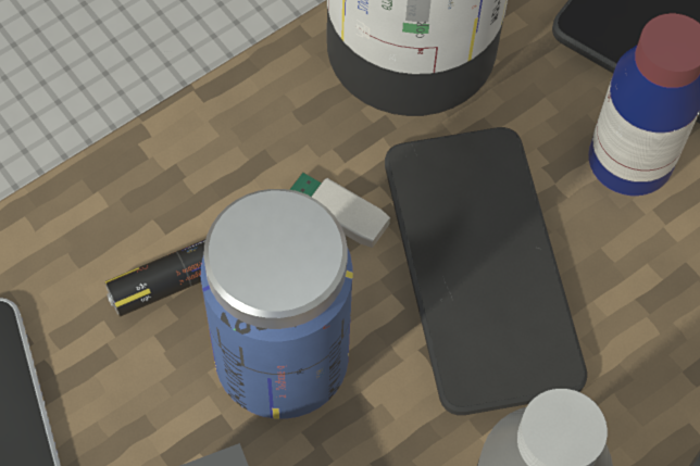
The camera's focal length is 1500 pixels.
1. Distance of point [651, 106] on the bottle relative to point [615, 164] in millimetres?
About 55 millimeters.
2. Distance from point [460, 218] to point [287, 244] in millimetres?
Roughly 152 millimeters in a straight line.
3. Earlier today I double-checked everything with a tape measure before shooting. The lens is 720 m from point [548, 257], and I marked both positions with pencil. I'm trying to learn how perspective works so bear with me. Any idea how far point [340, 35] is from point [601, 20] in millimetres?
It comes to 142 millimeters.
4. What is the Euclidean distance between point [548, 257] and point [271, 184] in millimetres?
Somewhere around 140 millimeters.
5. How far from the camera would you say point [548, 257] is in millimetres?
I think there's been a mix-up: it looks like 717 millimeters, not 720 m.
